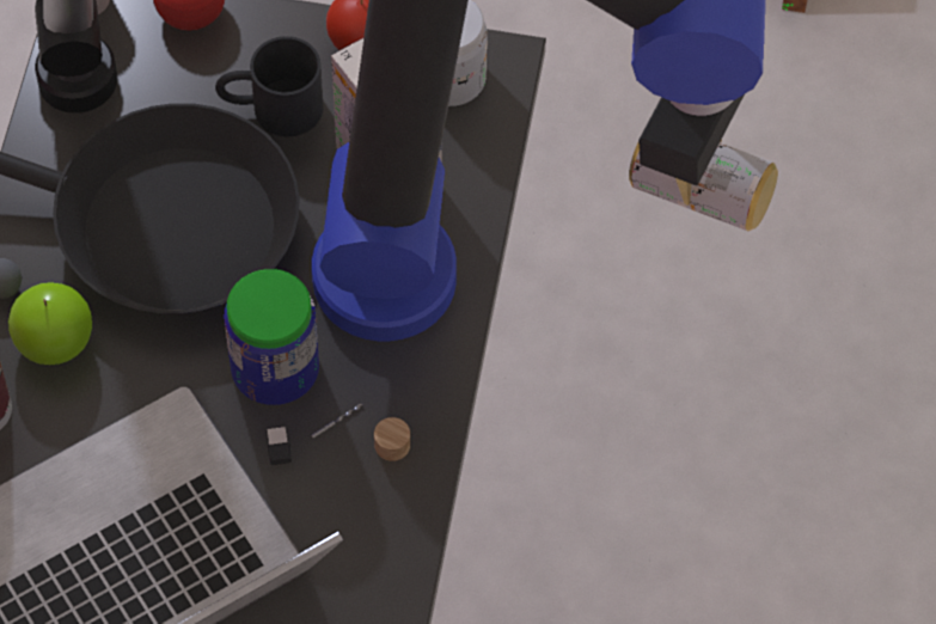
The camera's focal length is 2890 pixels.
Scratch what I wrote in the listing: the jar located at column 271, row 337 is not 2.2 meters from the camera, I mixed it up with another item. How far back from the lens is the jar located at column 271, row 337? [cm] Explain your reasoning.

Real span ≈ 8.2 cm
Edges: (227, 341), (315, 333)
Apparent span = √((315 − 227)² + (341 − 333)²) = 88 px
Distance from the camera = focal length × real span ÷ apparent span = 2890 × 8.2 ÷ 88 = 269.3 cm
